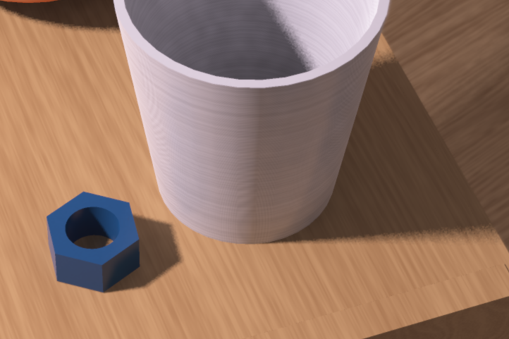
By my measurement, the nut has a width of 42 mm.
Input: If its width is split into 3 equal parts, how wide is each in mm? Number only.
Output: 14
